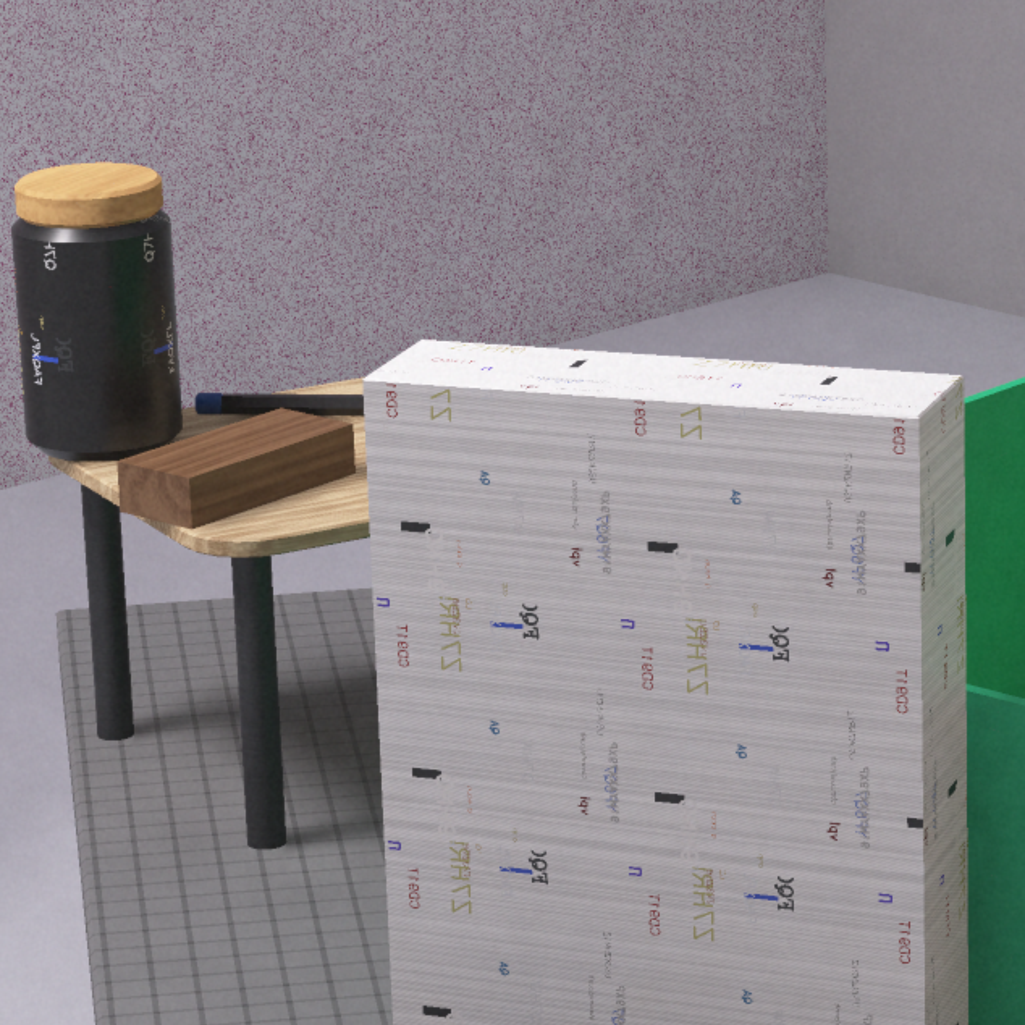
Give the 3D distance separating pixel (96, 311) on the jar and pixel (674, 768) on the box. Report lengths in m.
They're about 0.51 metres apart.
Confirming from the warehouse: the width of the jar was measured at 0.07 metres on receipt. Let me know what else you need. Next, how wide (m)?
0.07 metres wide.
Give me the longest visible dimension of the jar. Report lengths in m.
0.13 metres.
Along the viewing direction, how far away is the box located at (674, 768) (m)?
1.69 metres.
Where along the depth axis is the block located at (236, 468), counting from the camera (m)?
2.06 metres from the camera.
